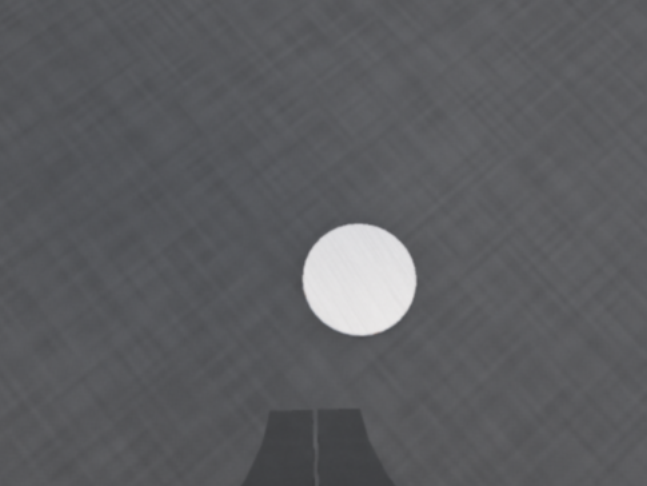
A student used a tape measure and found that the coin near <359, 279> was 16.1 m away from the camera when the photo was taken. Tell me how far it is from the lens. 16.1 m can't be right. It looks like about 16.1 centimeters.
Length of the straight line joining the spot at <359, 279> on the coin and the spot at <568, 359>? They're about 4.7 centimeters apart.
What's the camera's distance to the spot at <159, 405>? Approximately 15.5 centimeters.
